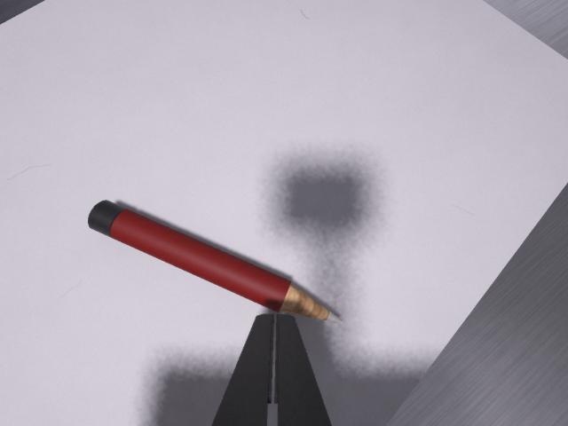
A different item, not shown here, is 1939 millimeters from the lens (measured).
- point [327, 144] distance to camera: 213 millimeters
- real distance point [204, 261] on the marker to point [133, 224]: 43 millimeters
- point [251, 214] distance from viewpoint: 194 millimeters
